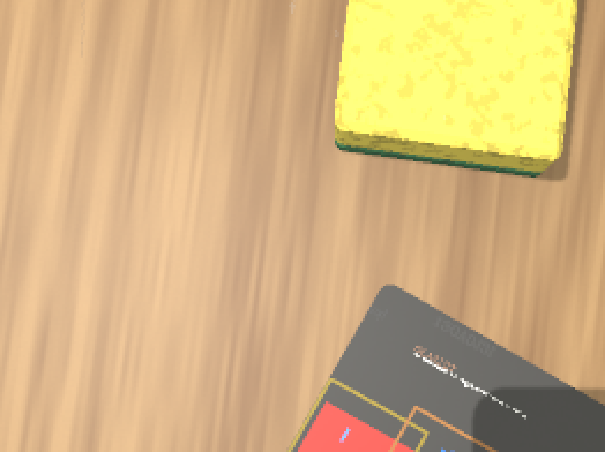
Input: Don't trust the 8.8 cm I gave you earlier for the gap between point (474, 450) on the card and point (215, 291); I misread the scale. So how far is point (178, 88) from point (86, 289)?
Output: Around 5.7 cm.
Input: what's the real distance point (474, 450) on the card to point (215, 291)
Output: Around 7.9 cm.
